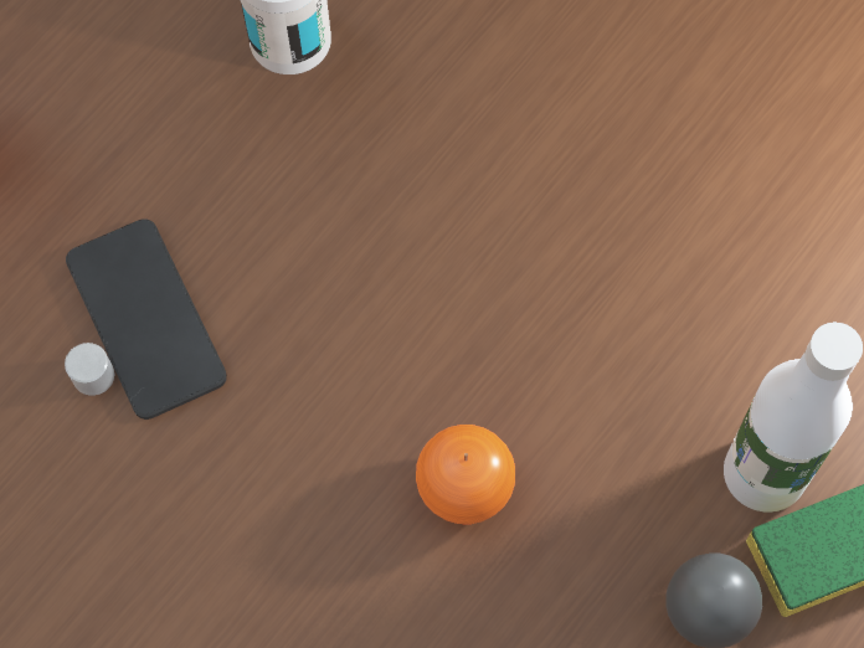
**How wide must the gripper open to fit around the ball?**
About 6.1 cm

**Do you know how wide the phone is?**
About 7.1 cm

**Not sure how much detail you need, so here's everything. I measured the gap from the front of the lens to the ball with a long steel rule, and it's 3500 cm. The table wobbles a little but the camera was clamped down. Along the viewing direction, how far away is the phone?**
About 120.7 cm

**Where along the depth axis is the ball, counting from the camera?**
That 3500 cm doesn't fit this picture. I'd estimate 107.9 cm.

